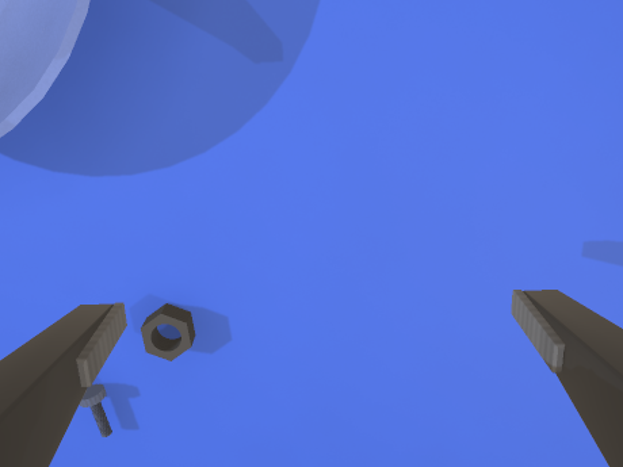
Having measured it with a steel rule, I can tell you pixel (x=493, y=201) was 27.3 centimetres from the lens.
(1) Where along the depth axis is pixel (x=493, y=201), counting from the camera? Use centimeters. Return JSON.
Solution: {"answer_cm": 27.3}
